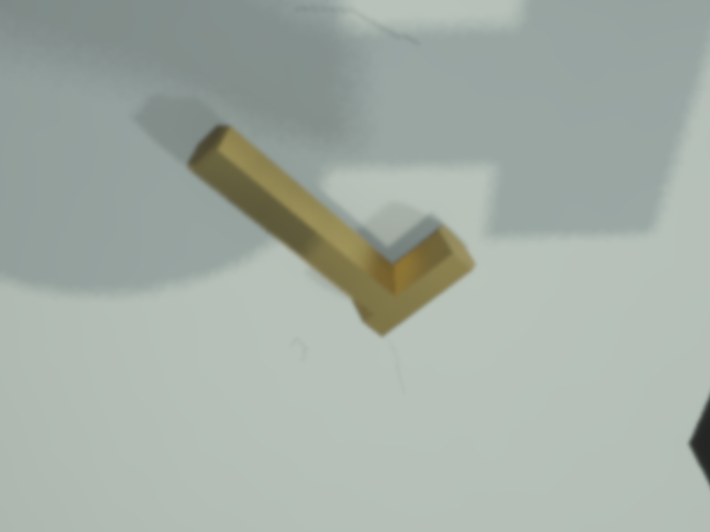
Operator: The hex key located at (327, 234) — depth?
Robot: 108 millimeters
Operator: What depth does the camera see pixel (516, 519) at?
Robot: 163 millimeters
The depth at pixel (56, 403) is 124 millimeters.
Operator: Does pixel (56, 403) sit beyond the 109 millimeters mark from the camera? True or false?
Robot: True
